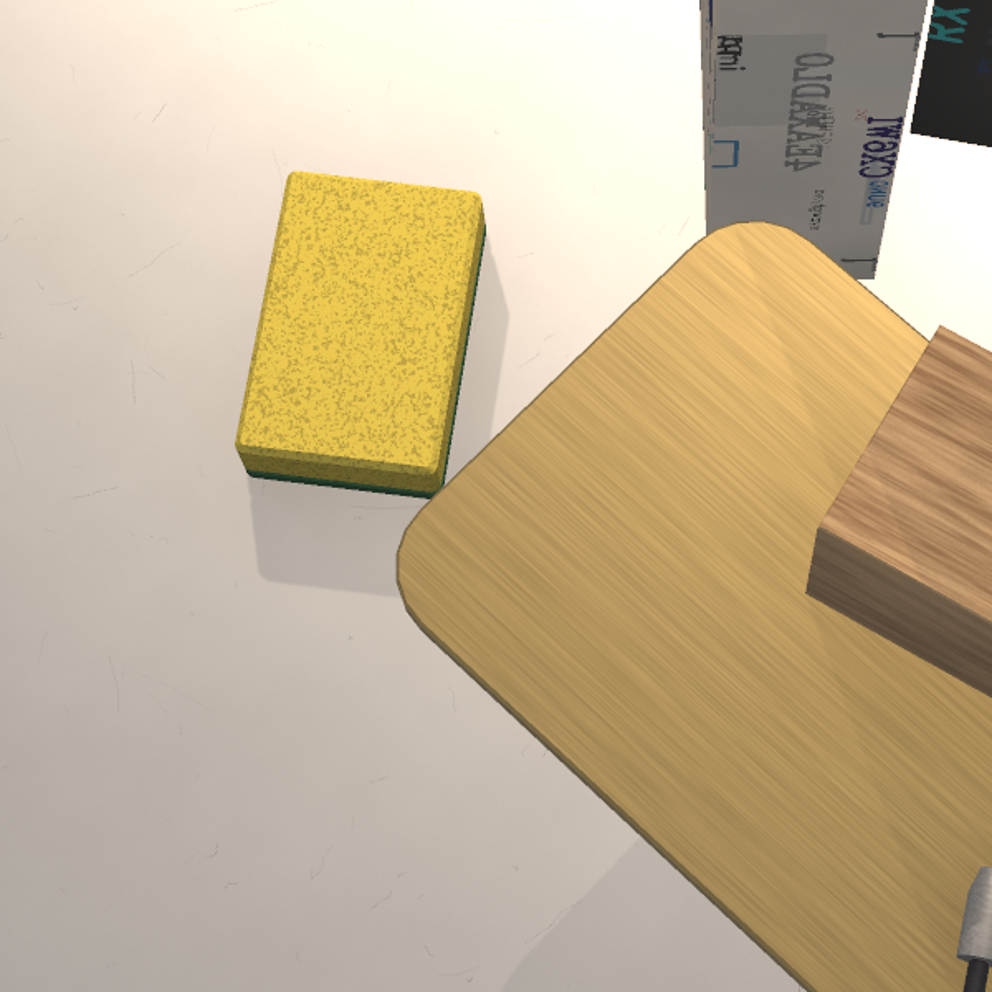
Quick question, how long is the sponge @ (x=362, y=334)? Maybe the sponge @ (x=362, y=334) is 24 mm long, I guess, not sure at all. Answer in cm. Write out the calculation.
Depth ≈ 78.2 cm
Edge pixels: (336, 486), (386, 182)
Apparent span = √((386 - 336)² + (486 - 182)²) = 308 px
Focal length ≈ 2540 px
Actual span = depth · apparent span / focal length = 78.2 · 308 / 2540 = 9.5 cm
